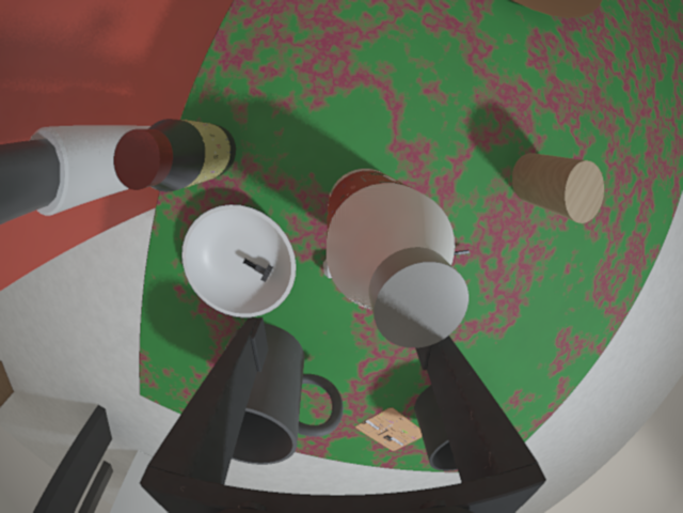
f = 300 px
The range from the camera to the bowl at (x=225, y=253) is 23.7 centimetres.
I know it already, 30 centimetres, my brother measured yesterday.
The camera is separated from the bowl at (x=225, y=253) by 30 centimetres.
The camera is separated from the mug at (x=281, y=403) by 24.3 centimetres.
